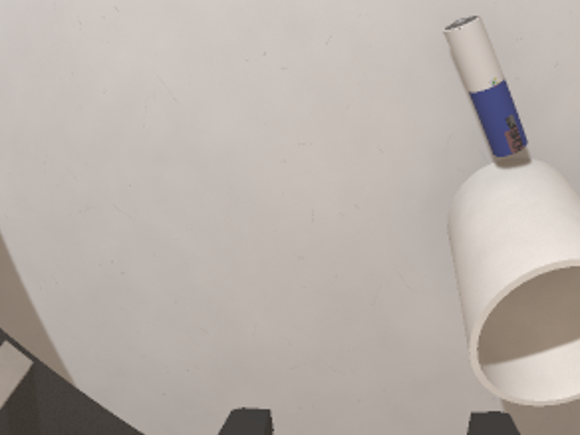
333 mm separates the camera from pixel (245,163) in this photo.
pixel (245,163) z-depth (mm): 333
